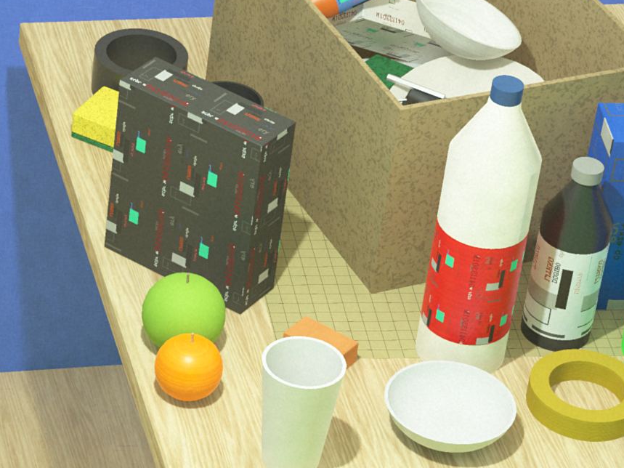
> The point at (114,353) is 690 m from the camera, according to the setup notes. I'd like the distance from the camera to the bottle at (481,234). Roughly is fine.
approximately 2.8 m
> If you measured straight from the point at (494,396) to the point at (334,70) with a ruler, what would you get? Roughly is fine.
approximately 0.4 m
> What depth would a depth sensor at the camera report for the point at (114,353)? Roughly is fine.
It looks closer to 3.9 m, so I'd double-check that 690 m.
